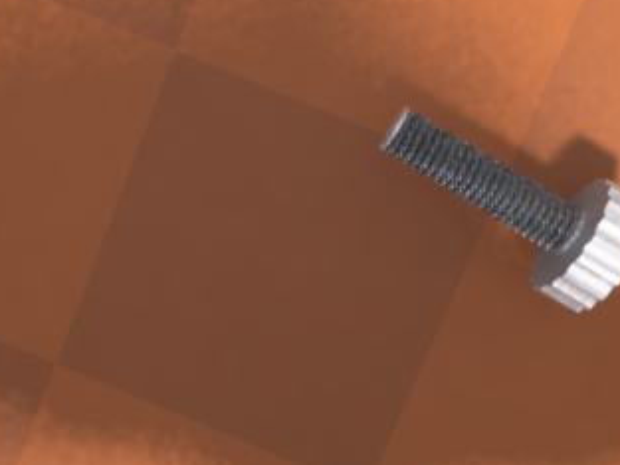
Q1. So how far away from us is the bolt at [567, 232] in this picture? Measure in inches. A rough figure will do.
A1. 5 in

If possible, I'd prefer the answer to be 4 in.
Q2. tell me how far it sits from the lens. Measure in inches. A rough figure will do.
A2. 5 in

